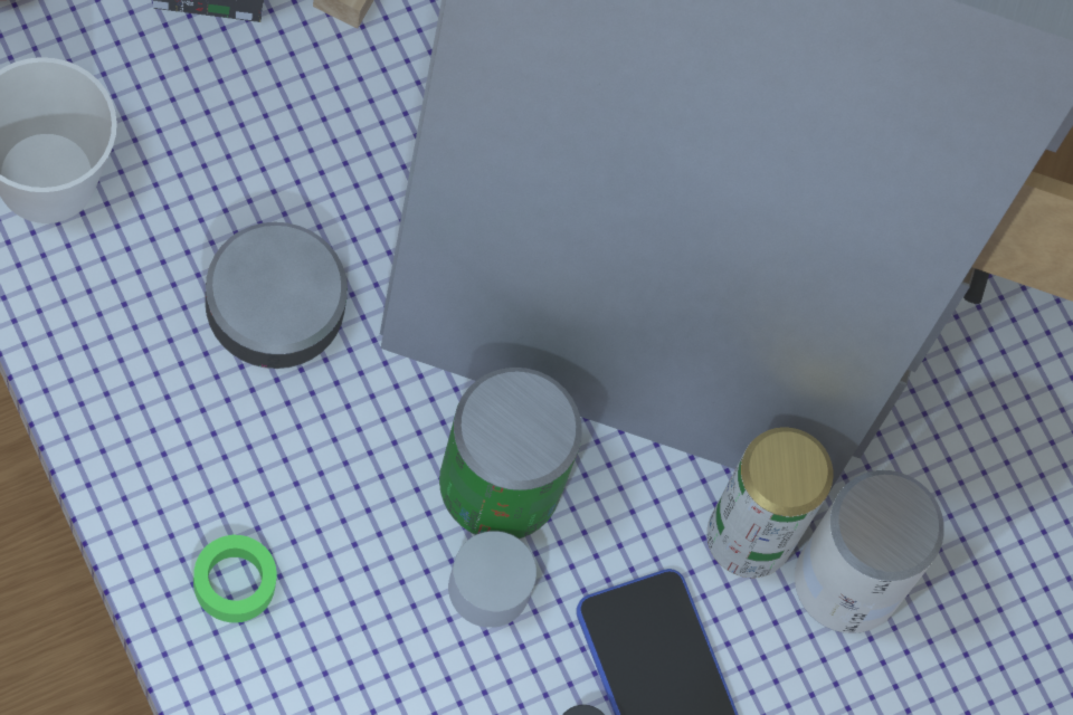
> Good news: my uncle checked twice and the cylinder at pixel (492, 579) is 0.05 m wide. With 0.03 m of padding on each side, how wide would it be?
0.11 m.
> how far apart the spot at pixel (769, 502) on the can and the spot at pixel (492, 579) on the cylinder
0.18 m.
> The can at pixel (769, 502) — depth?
1.95 m.
